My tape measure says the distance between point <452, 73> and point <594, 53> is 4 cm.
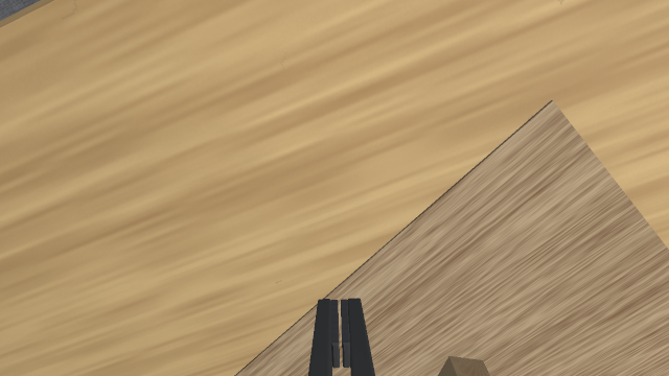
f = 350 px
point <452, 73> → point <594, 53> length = 4 cm
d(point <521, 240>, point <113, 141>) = 13.7 cm
